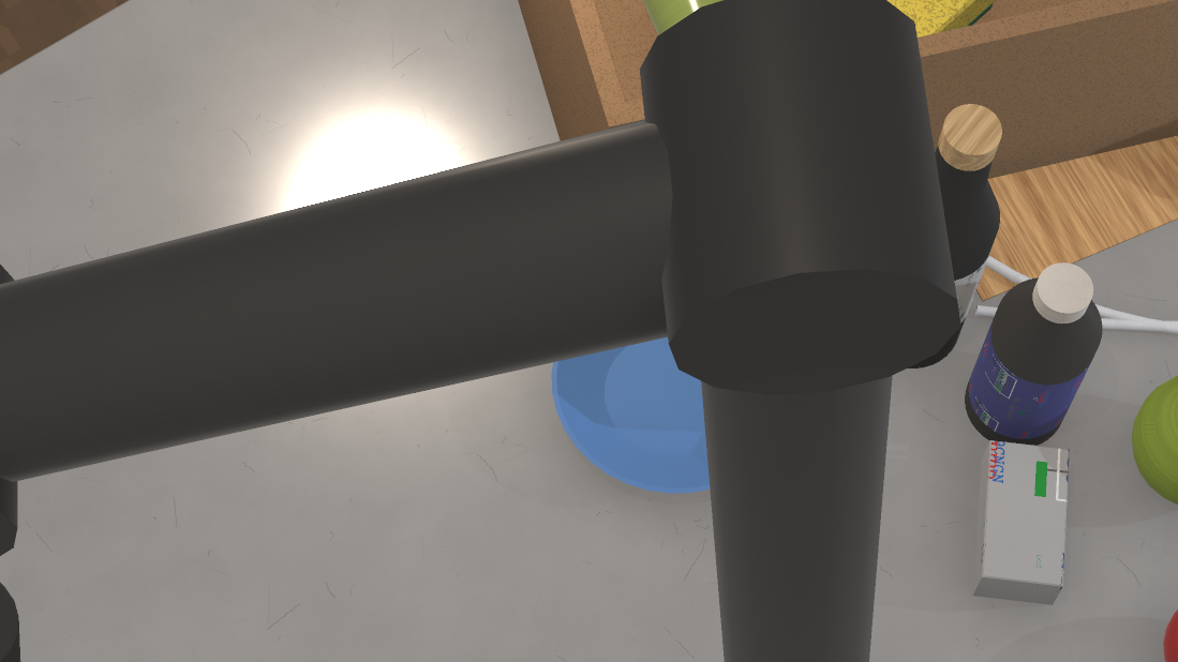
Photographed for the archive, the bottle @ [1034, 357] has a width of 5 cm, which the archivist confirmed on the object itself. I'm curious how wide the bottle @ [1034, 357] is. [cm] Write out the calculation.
Real size = 5.0 cm (from the question)
Answer: 5.0 cm
